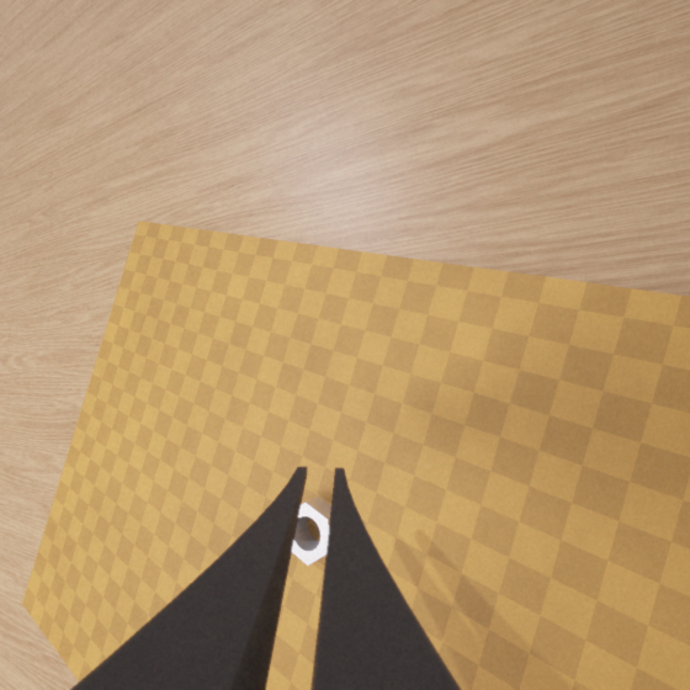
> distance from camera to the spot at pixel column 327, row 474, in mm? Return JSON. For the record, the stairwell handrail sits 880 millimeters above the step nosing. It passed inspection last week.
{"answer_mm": 191}
